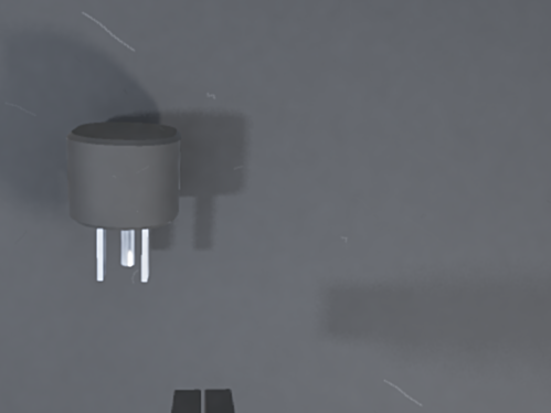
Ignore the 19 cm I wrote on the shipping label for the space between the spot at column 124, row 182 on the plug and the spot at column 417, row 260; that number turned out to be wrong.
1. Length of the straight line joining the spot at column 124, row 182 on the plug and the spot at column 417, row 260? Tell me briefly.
I'd say 10.7 cm.
